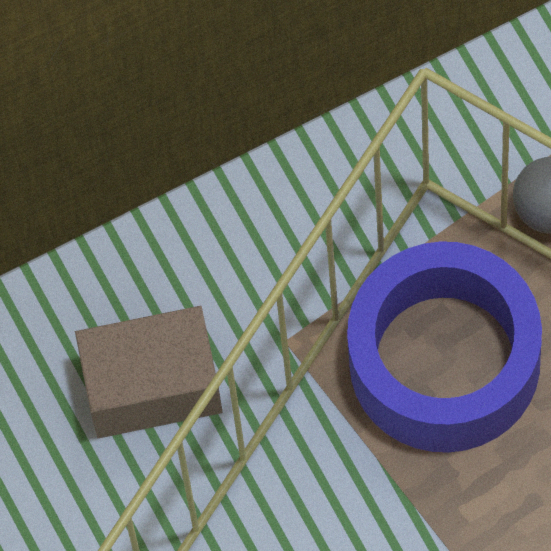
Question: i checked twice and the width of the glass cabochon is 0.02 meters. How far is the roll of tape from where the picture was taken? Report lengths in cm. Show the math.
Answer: Physical span ≈ 10.4 cm
Opposite edges: (348, 347), (540, 347)
Apparent span = 540 − 348 = 192 px
Focal length ≈ 4310 px
Depth = focal length × physical span / apparent span = 4310 × 10.4 / 192 = 233.5 cm
